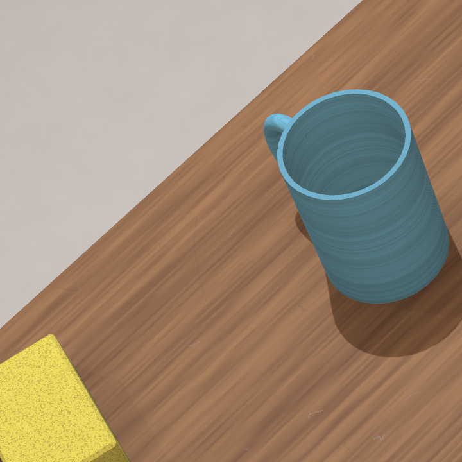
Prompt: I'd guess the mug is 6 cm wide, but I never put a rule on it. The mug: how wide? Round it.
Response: Roughly 7 cm

